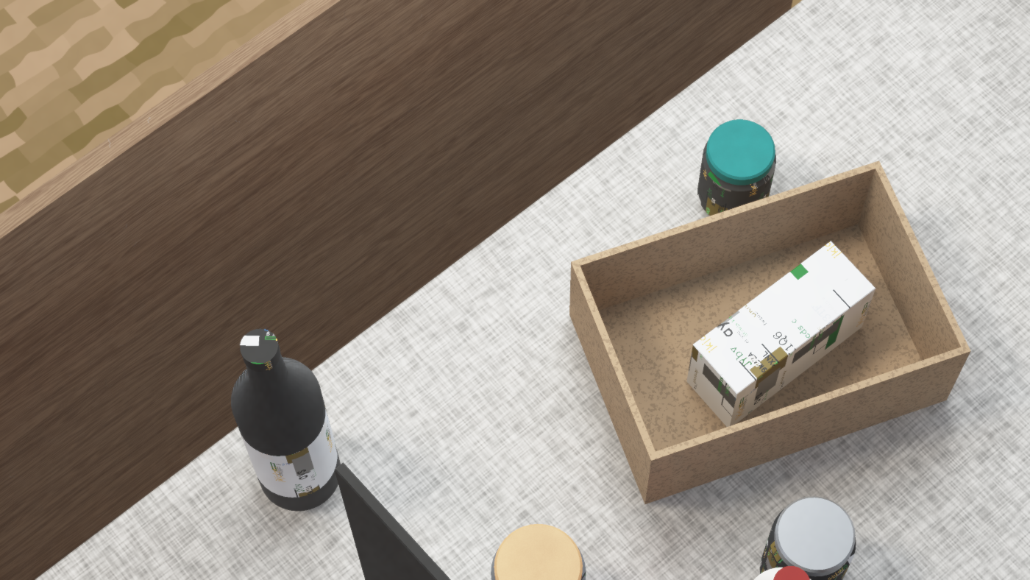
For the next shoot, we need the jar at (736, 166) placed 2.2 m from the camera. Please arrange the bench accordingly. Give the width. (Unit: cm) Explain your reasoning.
Distance ≈ 193.8 cm
Endpoints: (701, 163), (773, 174)
Span in the image = √((773 - 701)² + (174 - 163)²) = 73 px
Focal length ≈ 2080 px
Real span = distance · span in the image / focal length = 193.8 · 73 / 2080 = 6.8 cm
